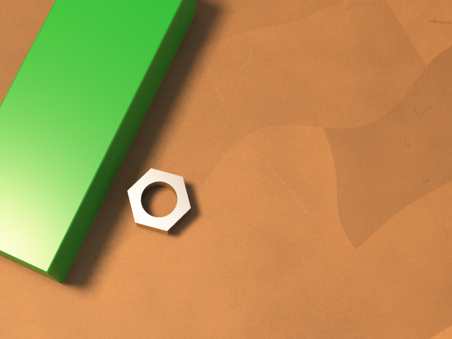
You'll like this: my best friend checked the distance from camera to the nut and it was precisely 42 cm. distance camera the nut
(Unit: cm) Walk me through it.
Distance ≈ 42.0 cm (your figure)
There's nothing to calculate: the depth is 42.0 cm.
